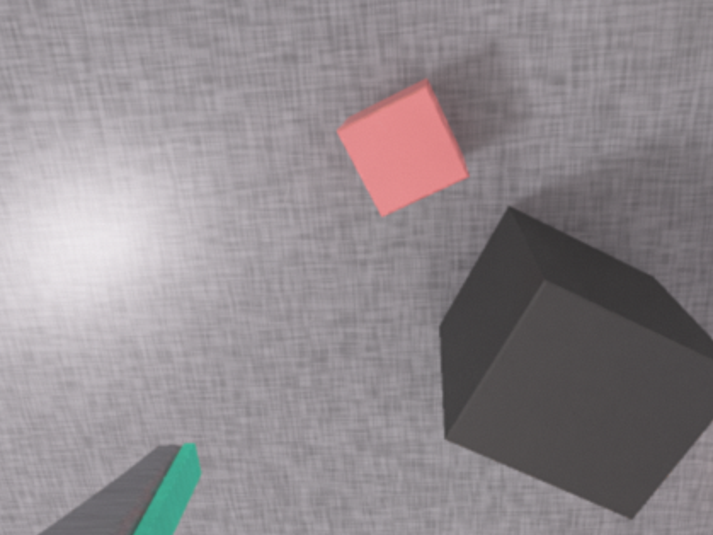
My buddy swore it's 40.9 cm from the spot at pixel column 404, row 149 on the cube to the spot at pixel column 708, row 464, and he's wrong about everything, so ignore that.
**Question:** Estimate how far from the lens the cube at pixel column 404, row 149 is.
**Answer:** About 19.3 cm.

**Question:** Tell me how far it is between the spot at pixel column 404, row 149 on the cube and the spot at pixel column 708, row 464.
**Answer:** roughly 22 cm

